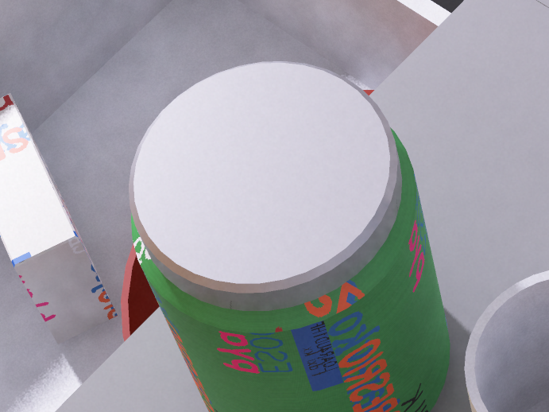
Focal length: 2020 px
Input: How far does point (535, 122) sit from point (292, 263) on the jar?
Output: It comes to 19.1 centimeters.
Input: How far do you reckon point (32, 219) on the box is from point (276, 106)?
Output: About 24 centimeters.
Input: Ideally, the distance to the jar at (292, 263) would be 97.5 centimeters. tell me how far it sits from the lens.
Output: Its depth is about 58.3 centimeters.
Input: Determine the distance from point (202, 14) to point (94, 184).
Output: I get 10.1 centimeters.
